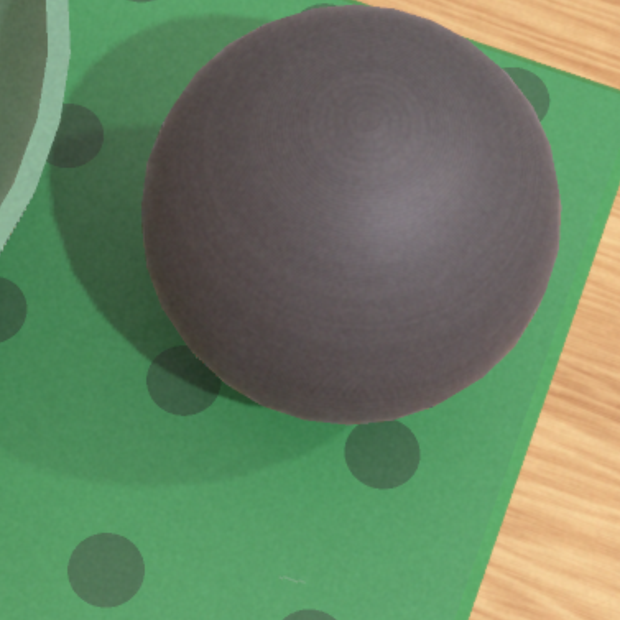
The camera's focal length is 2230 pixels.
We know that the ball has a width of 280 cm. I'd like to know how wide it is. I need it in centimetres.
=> It looks closer to 5.5 cm, so I'd double-check that 280 cm.
